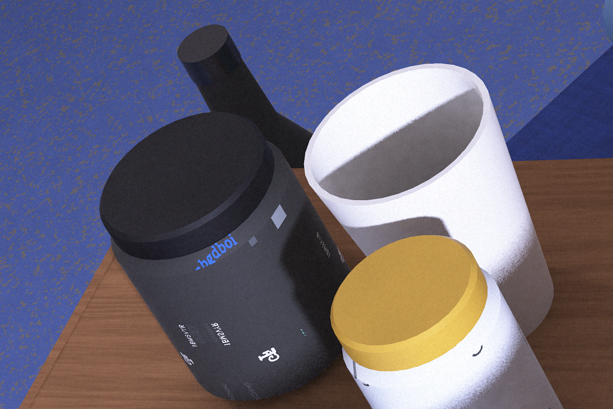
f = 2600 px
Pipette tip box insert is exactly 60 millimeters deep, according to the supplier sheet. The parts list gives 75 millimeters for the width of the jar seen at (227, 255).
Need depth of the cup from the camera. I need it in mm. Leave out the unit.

1002

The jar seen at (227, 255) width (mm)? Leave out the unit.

75

